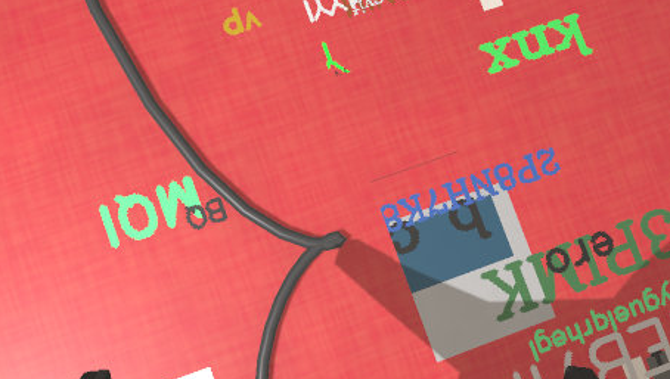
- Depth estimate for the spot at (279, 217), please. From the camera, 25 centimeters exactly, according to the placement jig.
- 25 centimeters.
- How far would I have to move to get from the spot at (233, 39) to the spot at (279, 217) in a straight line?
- ~8 centimeters.
